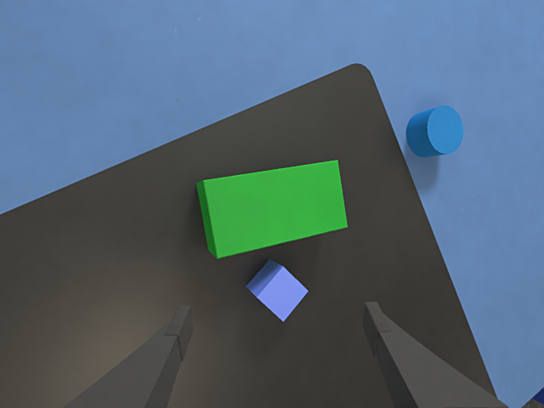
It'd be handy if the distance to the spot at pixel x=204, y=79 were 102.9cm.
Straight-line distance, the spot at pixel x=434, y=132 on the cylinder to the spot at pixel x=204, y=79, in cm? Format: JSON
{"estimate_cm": 21.7}

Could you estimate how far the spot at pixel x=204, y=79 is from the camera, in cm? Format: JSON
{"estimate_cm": 24.7}

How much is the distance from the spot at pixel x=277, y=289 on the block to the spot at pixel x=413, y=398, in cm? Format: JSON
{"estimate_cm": 13.4}

